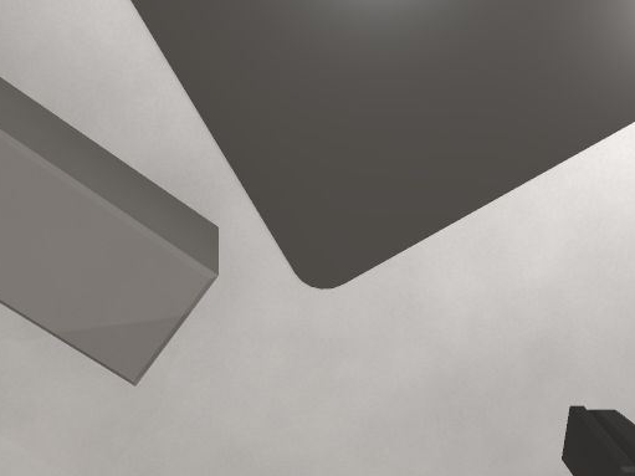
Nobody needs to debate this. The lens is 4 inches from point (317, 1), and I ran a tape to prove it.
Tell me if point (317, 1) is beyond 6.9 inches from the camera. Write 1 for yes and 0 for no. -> 0
